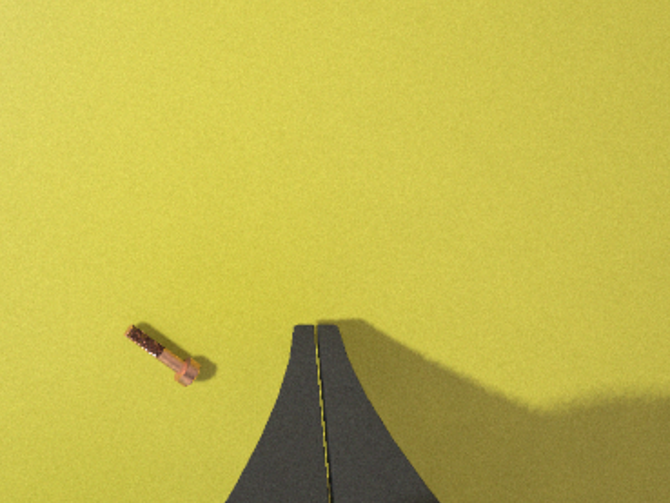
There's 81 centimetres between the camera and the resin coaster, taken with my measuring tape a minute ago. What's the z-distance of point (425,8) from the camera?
Approximately 13.3 centimetres.

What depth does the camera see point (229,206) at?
Approximately 13.6 centimetres.

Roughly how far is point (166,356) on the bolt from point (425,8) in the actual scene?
Estimated: 8.8 centimetres.

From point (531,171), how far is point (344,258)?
Roughly 4.5 centimetres in a straight line.

